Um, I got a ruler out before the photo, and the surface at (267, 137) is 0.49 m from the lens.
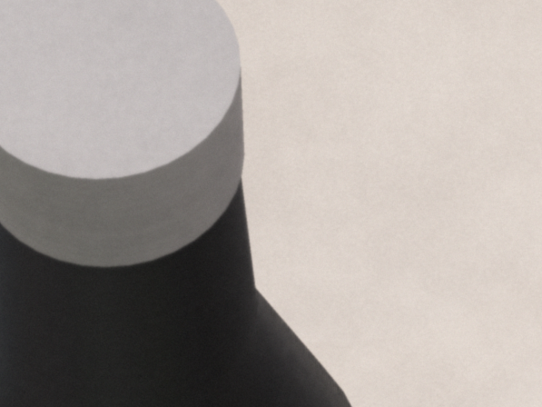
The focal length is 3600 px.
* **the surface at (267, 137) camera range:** 0.49 m
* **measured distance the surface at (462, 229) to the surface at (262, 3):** 0.05 m
